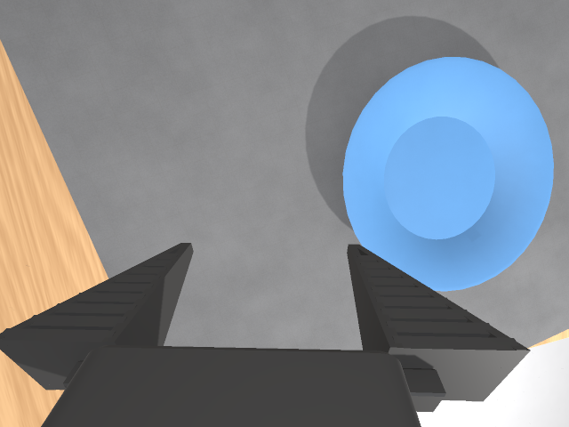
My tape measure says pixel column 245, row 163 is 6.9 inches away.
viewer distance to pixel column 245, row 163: 6.9 inches
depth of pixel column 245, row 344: 7.3 inches
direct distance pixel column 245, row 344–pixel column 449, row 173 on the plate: 7.5 inches
